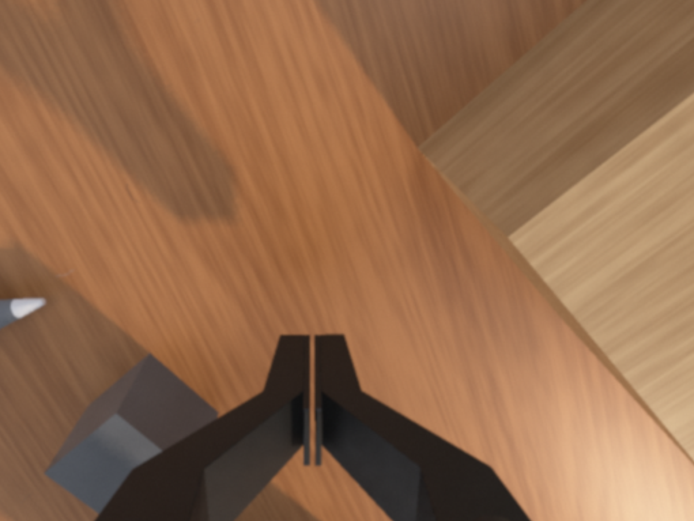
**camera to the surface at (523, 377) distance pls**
15.1 cm

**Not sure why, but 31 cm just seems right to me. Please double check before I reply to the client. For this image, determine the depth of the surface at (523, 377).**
15.1 cm

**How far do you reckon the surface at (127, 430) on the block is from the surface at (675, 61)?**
12.3 cm

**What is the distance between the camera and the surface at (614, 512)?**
17.1 cm

